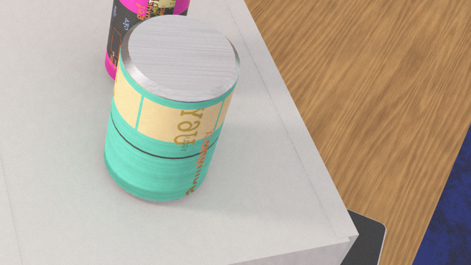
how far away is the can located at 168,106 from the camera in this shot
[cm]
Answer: 46
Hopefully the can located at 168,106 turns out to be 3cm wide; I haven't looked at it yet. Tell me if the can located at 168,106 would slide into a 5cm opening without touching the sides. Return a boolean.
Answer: false
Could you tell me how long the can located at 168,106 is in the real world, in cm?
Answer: 13
